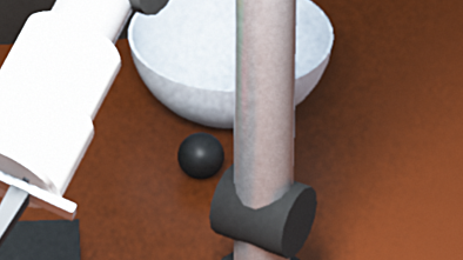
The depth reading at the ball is 2.21 meters.
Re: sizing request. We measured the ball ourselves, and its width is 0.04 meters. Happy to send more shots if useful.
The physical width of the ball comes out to 0.04 meters.
